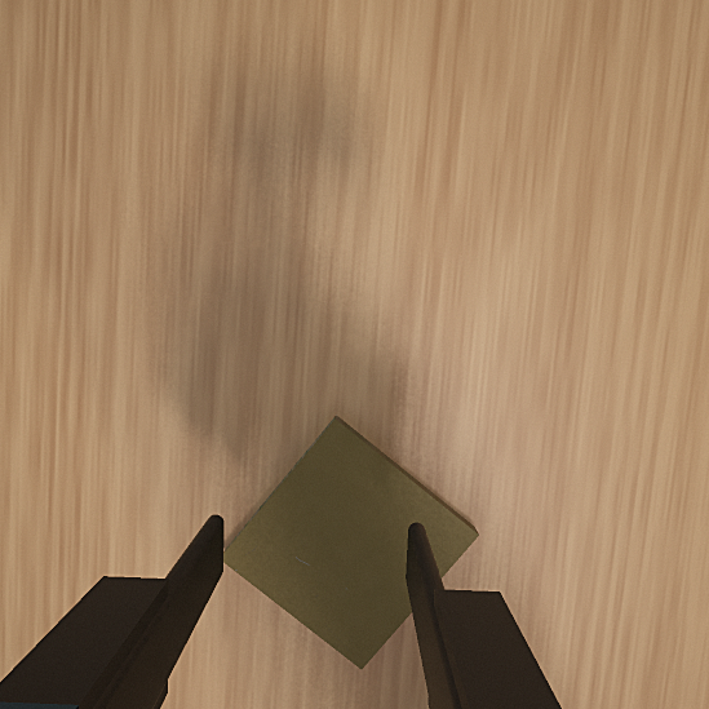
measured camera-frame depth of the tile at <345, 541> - 8.1 in
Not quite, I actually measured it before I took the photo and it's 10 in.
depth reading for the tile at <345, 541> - 10 in
